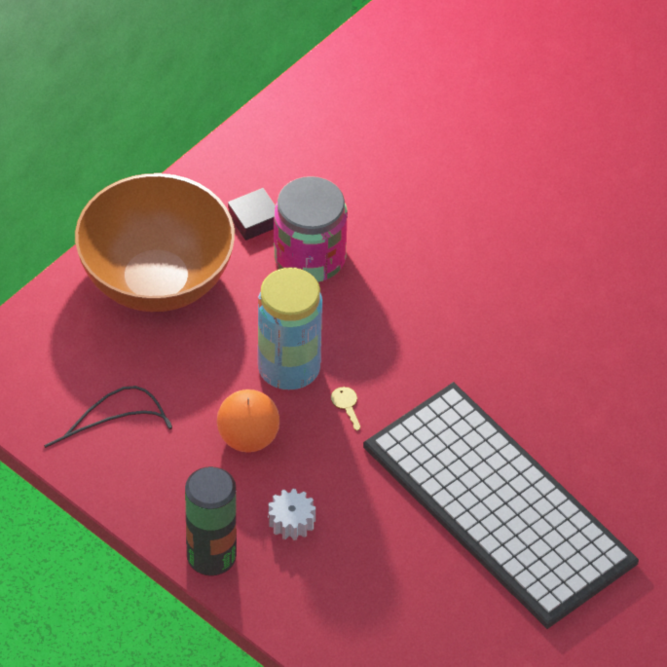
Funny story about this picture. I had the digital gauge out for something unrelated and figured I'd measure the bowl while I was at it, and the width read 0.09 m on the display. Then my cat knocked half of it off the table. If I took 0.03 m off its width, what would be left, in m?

0.06 m

